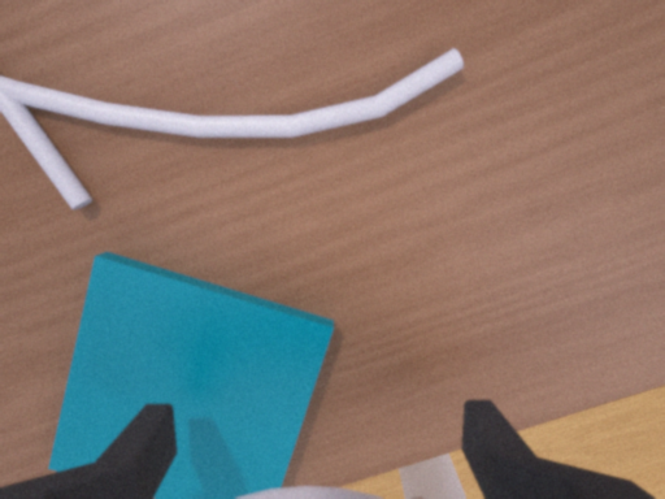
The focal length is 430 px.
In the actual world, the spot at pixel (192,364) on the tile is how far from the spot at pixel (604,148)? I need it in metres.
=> 0.145 m
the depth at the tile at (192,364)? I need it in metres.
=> 0.138 m
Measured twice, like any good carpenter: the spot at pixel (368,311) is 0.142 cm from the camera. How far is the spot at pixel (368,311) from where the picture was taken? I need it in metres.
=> That 0.142 cm doesn't fit this picture. I'd estimate 0.142 m.
